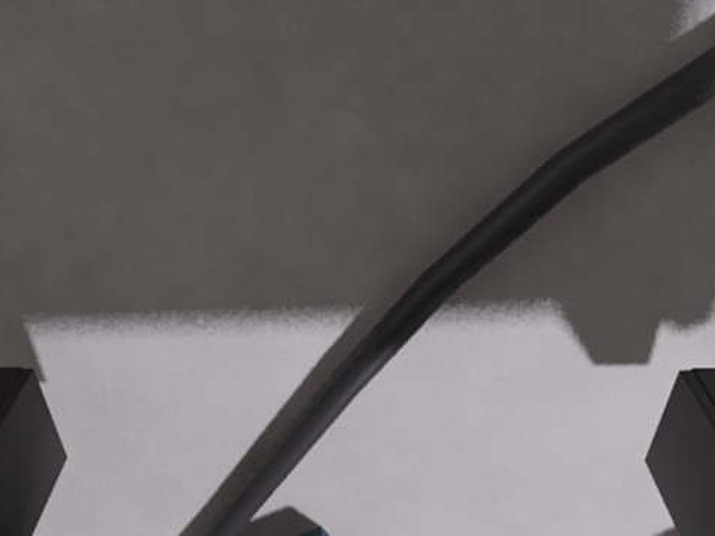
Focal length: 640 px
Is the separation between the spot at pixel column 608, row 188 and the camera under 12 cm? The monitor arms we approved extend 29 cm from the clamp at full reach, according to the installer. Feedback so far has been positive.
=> yep
